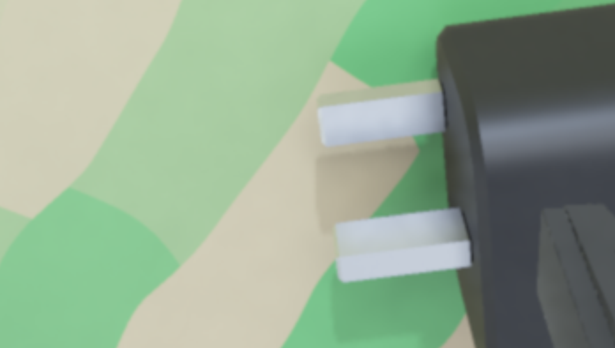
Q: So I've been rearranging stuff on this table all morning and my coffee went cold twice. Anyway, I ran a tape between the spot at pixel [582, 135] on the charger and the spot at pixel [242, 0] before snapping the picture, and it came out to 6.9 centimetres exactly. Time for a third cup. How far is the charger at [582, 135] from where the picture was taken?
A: 18.5 centimetres
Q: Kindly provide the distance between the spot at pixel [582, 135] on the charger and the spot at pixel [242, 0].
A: 6.9 centimetres
